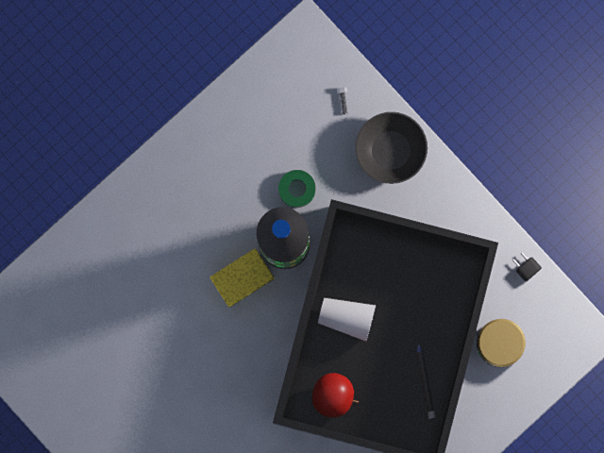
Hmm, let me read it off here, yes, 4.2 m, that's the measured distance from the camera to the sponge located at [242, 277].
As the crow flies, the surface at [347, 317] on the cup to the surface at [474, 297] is 0.2 m.
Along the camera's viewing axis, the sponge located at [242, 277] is 4.2 m out.
